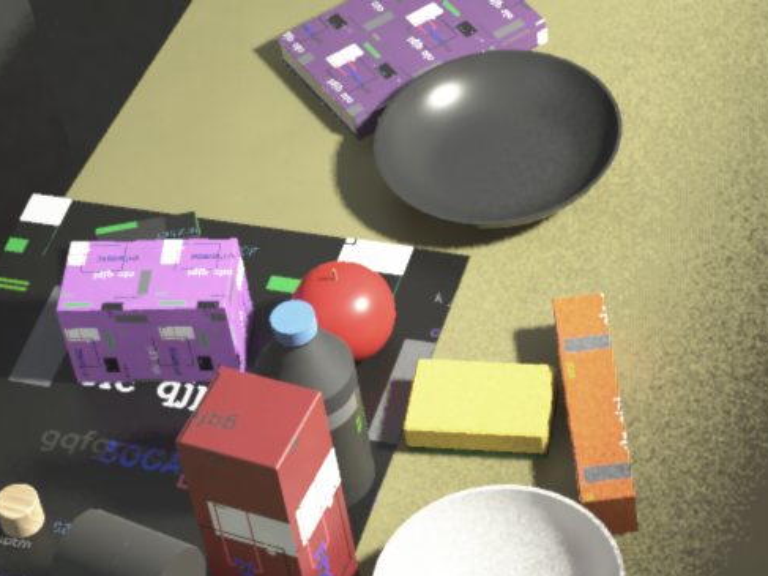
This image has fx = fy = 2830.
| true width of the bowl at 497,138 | 0.19 meters. |
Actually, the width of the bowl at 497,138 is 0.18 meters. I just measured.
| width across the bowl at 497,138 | 0.18 meters. |
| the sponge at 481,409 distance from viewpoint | 1.91 meters. |
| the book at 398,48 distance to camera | 2.16 meters. |
